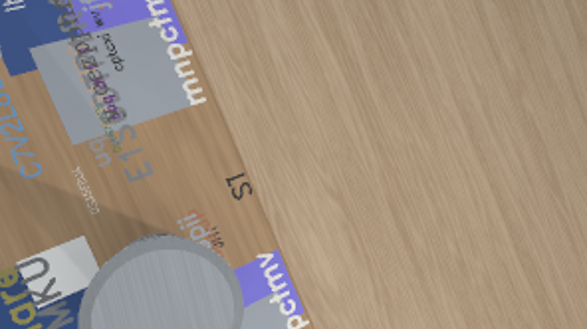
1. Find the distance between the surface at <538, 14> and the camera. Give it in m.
1.369
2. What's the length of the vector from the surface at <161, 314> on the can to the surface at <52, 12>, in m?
0.208
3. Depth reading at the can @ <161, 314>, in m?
0.19
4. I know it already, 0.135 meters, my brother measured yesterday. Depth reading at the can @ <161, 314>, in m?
0.135
